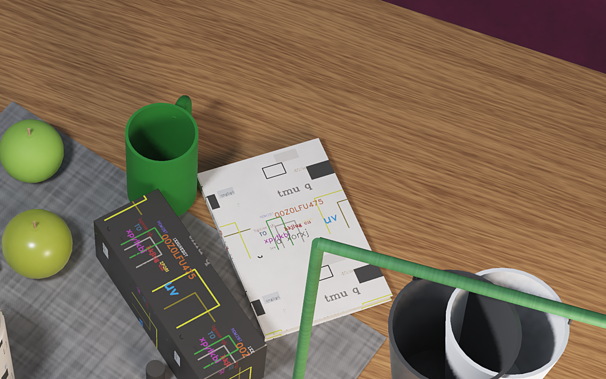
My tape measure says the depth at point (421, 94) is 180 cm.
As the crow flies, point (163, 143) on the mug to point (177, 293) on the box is 19 cm.
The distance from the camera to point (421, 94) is 180 cm.
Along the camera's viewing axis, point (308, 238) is 168 cm out.
